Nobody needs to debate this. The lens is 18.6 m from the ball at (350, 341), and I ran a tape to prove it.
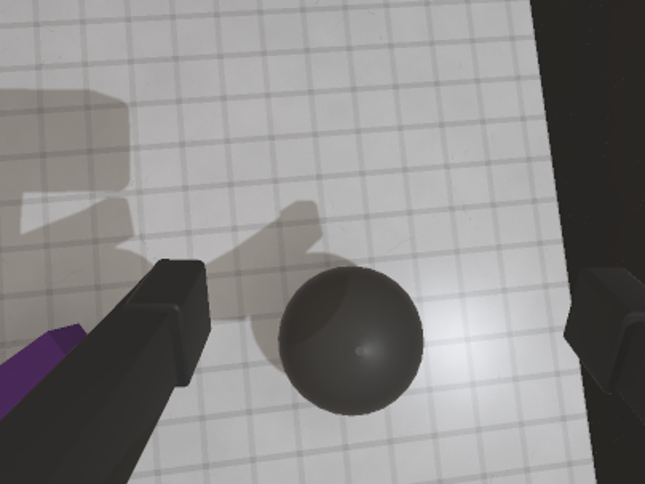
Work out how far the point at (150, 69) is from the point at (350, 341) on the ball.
Around 18.2 cm.
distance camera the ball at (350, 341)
That 18.6 m doesn't fit this picture. I'd estimate 18.6 cm.
